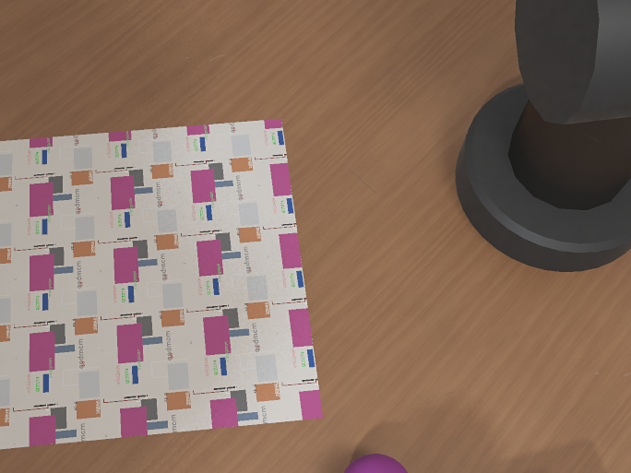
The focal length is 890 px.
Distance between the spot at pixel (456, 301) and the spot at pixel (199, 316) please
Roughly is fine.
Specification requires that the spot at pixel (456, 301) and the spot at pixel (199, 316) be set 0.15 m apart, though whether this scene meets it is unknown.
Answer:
Around 0.16 m, point to point.
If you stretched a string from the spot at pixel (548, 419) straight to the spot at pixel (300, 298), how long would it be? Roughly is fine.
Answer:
My estimate is 0.16 m.
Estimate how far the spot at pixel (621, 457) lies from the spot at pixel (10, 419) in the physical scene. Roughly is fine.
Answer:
0.35 m
